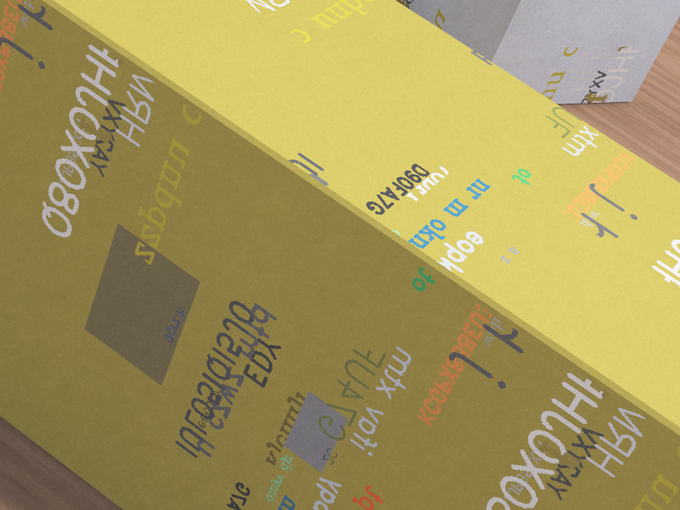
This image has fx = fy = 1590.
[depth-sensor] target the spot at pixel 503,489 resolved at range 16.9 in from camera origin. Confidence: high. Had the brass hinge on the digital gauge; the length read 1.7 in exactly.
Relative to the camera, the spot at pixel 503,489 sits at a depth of 16.9 in.
